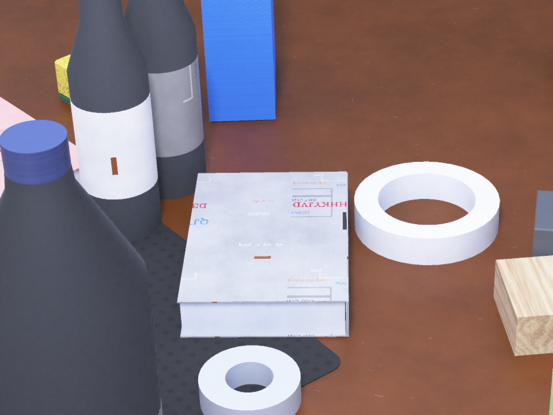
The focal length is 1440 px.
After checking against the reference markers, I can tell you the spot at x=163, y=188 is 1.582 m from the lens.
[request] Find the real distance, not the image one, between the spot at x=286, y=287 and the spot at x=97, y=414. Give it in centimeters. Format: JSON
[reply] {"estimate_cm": 47.9}
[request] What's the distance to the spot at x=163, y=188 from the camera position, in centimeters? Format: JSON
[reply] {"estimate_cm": 158.2}
